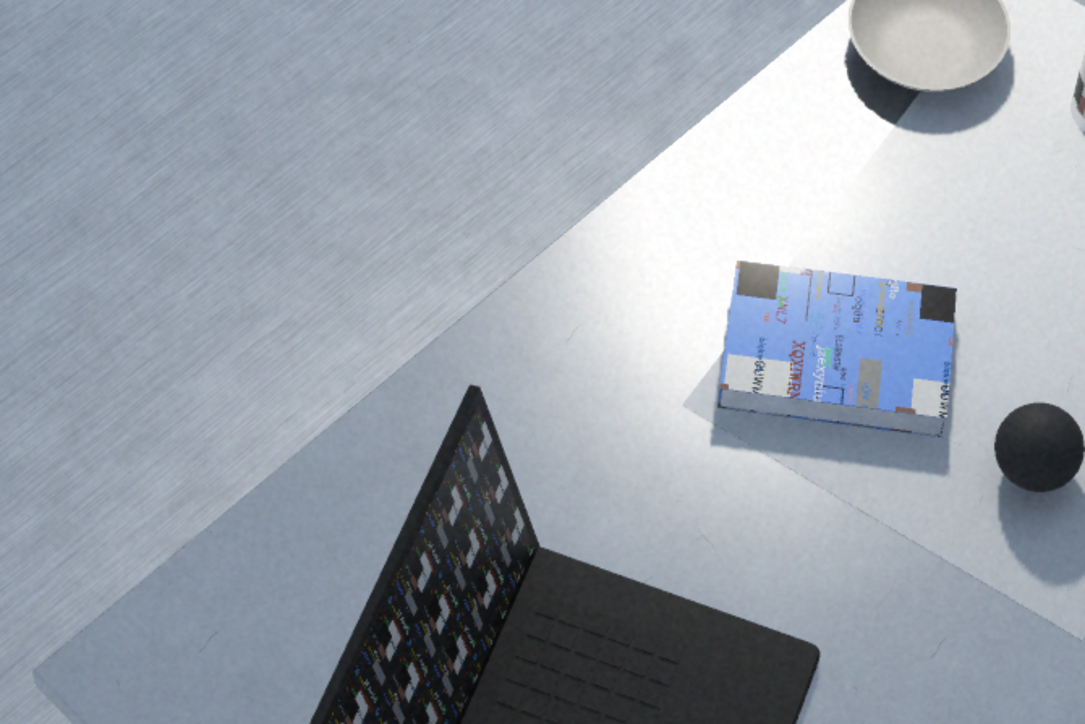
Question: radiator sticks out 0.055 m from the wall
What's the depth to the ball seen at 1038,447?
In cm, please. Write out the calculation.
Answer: Actual size ≈ 6.5 cm
Opposite edges: (1007, 415), (1070, 478)
Apparent size = √((1070 − 1007)² + (478 − 415)²) = 89 px
Focal length ≈ 3080 px
Depth = focal length × actual size / apparent size = 3080 × 6.5 / 89 = 224.9 cm
